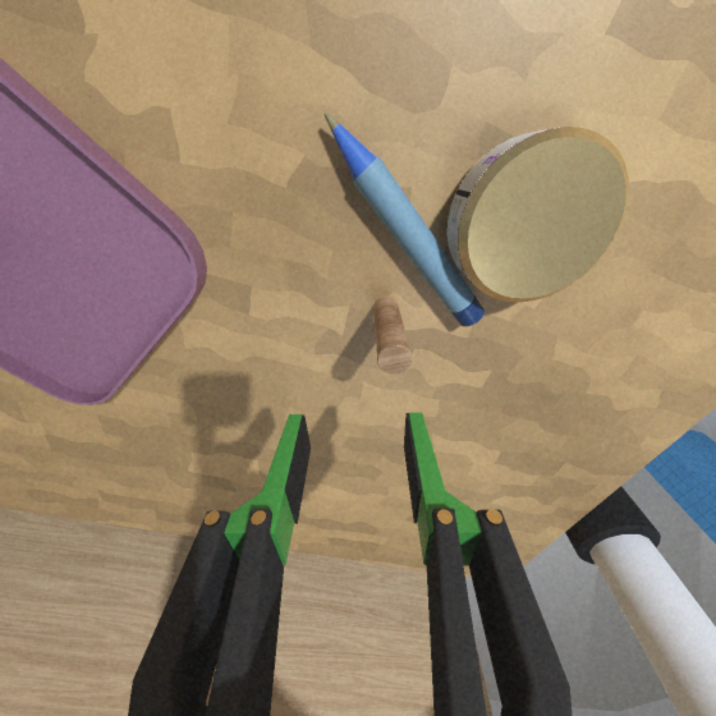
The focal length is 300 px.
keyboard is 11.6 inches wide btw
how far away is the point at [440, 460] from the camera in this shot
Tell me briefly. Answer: Maybe 12.1 inches.
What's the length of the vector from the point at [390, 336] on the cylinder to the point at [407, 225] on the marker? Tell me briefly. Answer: Roughly 2.6 inches.
